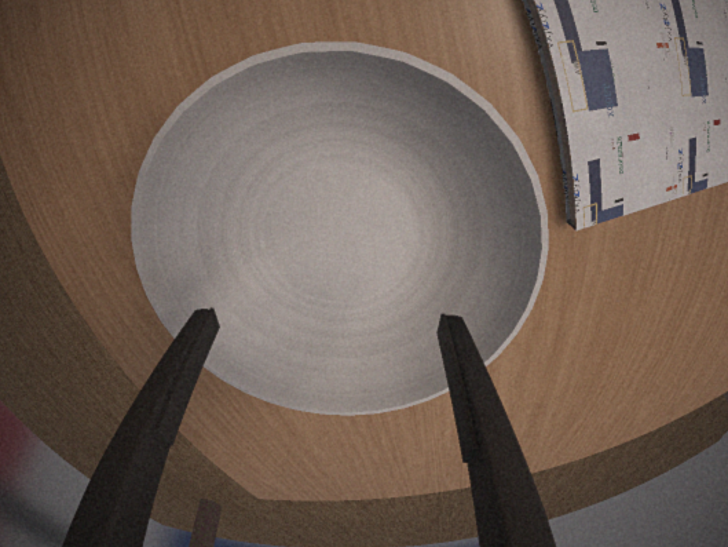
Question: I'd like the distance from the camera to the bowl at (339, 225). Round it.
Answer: About 0.16 m

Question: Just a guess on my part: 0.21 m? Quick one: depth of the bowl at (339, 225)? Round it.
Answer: About 0.16 m

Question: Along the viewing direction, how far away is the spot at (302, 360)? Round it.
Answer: About 0.18 m

